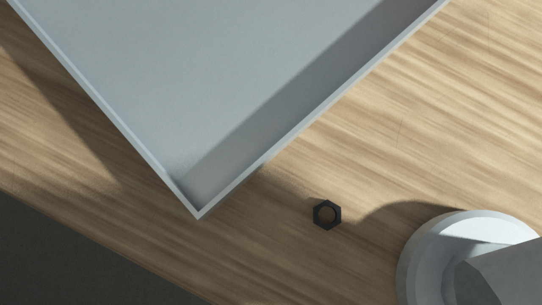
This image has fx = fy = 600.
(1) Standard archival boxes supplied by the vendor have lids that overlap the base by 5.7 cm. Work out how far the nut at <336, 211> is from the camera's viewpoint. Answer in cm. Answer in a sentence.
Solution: The nut at <336, 211> sits 35 cm from the camera.
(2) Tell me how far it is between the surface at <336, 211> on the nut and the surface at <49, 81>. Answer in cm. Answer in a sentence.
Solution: In the real scene, the surface at <336, 211> on the nut and the surface at <49, 81> are separated by 19 cm, point to point.
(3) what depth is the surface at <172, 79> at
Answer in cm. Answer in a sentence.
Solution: The surface at <172, 79> sits 37 cm from the camera.
